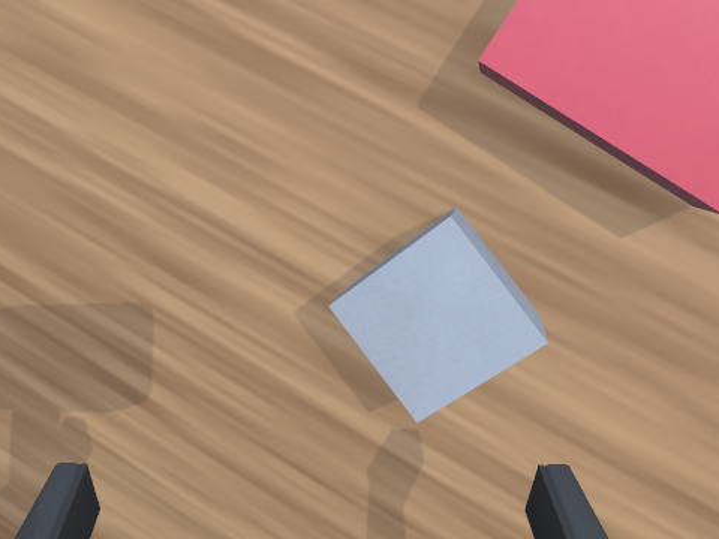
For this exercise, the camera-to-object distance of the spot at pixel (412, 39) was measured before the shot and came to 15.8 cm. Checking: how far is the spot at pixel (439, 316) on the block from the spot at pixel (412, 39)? 7.3 cm.
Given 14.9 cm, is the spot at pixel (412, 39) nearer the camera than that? No.
